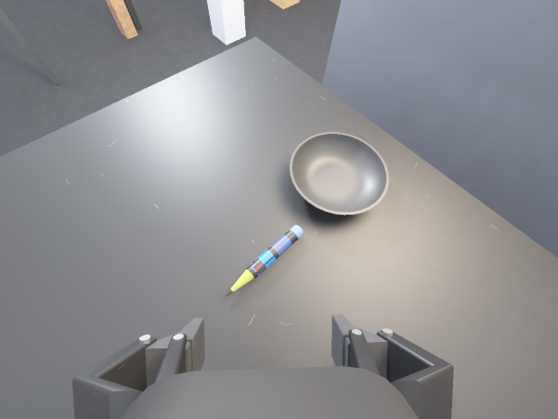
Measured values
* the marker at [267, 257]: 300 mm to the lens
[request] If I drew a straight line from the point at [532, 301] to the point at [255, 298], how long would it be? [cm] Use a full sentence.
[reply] Taking depth into account, the point at [532, 301] and the point at [255, 298] are 33.8 cm apart.
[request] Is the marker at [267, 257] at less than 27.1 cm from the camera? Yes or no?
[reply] no
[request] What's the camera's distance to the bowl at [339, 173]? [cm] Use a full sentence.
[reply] The z-distance from the camera to the bowl at [339, 173] is 37.5 cm.
